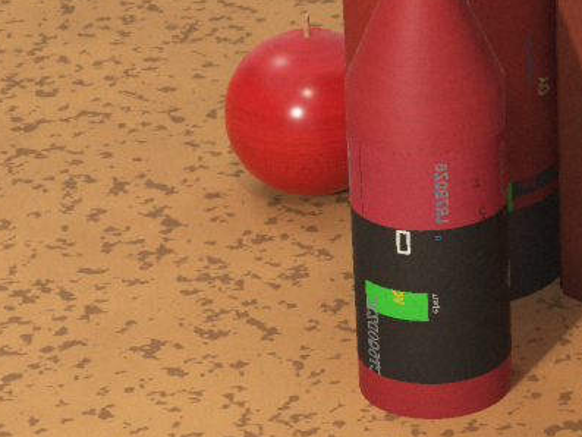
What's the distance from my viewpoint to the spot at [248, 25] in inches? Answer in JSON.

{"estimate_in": 58.1}

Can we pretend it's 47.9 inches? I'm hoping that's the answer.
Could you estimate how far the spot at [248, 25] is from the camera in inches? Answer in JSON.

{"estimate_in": 58.1}

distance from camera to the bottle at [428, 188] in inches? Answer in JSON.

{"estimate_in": 41.9}

